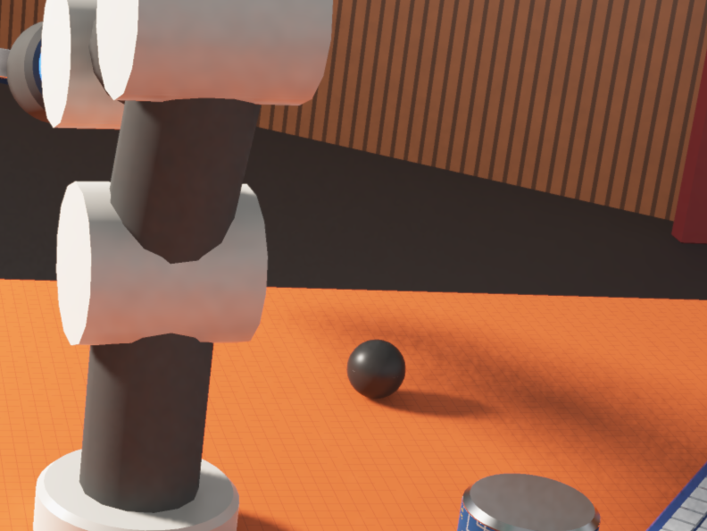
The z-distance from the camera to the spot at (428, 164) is 190.4 inches.
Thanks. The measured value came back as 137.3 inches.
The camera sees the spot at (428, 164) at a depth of 137.3 inches.
